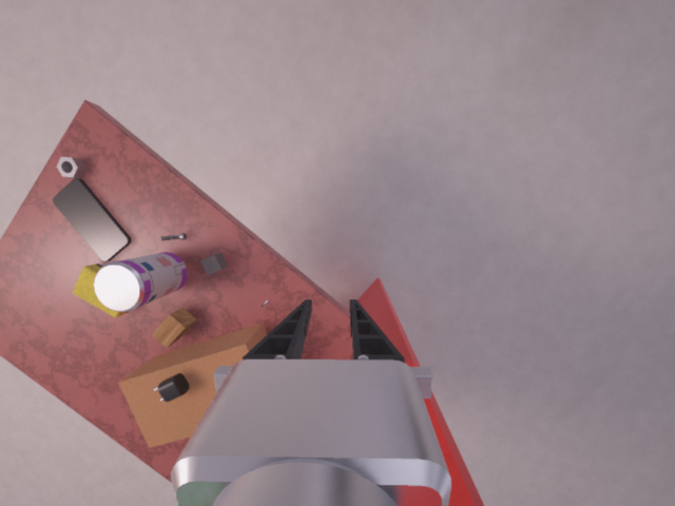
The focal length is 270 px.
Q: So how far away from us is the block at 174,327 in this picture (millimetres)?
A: 461 mm
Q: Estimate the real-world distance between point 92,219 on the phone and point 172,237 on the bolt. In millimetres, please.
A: 148 mm
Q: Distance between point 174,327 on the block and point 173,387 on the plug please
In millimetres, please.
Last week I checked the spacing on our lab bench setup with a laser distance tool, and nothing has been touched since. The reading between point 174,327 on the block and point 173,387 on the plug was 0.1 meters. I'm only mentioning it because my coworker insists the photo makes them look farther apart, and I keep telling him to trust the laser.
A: 100 mm
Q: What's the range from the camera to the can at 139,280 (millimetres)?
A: 367 mm
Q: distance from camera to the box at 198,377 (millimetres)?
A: 413 mm
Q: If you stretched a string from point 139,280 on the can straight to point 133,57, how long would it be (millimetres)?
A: 1189 mm
